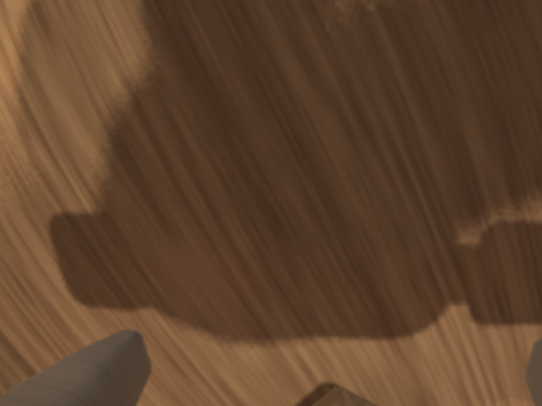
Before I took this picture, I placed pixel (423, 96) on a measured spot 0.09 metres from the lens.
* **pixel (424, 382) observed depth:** 0.12 metres
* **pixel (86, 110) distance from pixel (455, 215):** 0.1 metres
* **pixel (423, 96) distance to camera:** 0.09 metres
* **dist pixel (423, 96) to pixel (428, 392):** 0.09 metres
